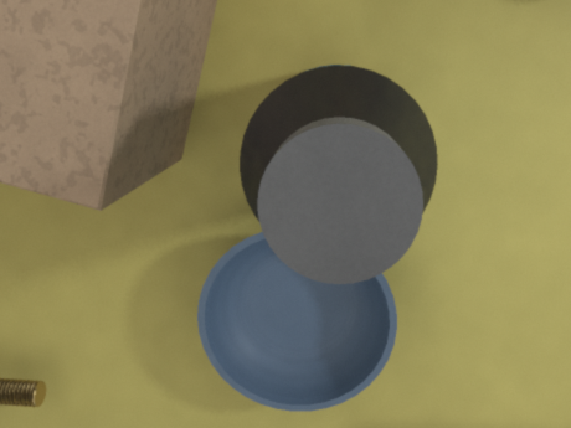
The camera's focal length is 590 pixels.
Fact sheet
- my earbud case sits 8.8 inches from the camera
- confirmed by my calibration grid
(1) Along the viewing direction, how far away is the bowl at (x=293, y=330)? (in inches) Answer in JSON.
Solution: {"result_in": 10.3}
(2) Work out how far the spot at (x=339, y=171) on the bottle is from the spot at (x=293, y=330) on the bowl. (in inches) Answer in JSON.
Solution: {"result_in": 6.6}
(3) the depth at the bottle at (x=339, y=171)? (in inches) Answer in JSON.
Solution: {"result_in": 4.1}
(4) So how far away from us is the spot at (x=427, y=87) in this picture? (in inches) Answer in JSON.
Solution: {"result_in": 9.2}
